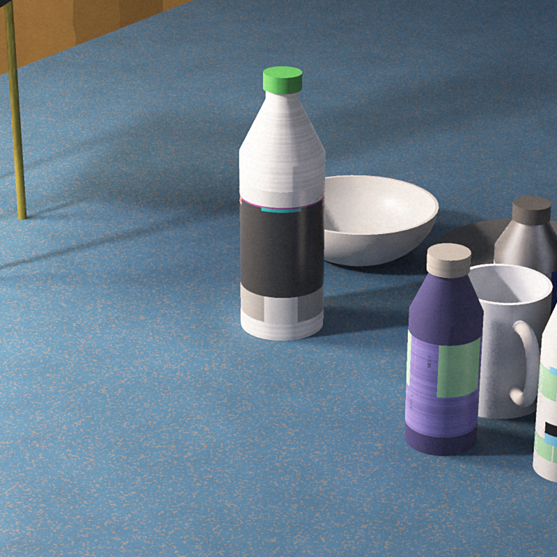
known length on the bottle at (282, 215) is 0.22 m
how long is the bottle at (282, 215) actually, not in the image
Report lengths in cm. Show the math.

Physical span ≈ 22.0 cm (your figure)
No estimate is needed, so the answer is 22.0 cm.
